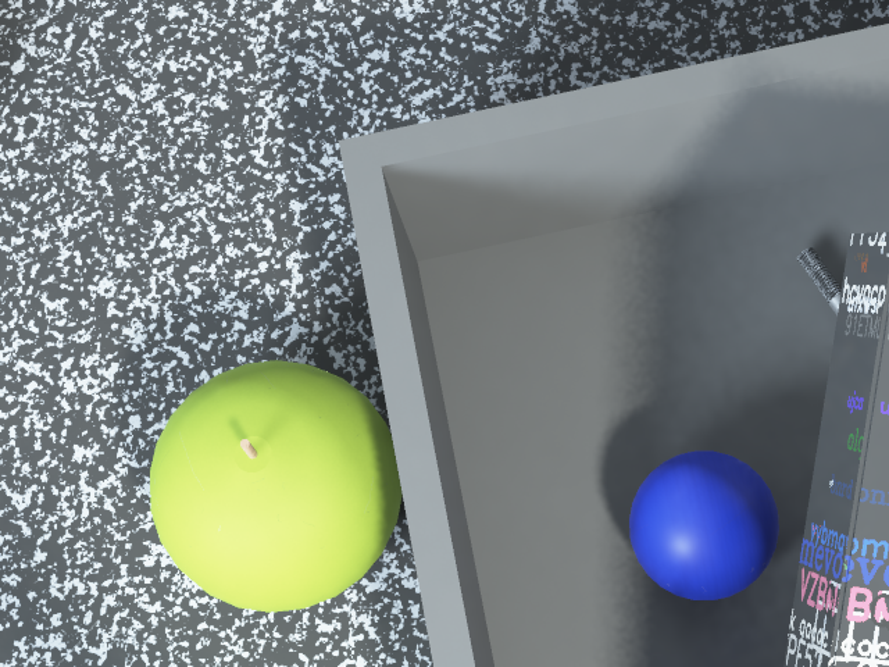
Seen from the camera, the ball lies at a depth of 0.58 metres.
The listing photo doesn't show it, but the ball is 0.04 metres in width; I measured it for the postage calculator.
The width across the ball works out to 0.04 metres.
